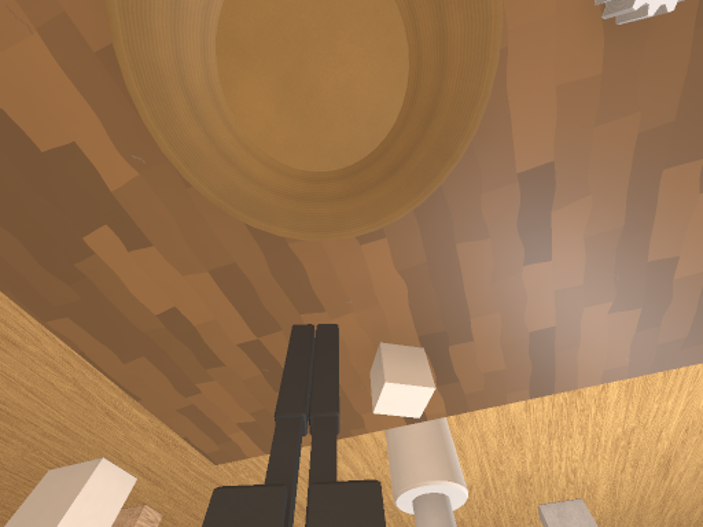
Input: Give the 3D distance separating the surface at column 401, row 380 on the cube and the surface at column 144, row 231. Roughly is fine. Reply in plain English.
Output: From the surface at column 401, row 380 on the cube to the surface at column 144, row 231 it is 20 cm.
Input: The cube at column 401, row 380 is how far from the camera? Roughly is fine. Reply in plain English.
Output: The distance between the lens and the cube at column 401, row 380 is 20 cm.
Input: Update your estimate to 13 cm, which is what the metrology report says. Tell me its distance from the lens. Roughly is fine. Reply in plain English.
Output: The camera sees the cube at column 401, row 380 at a depth of 13 cm.
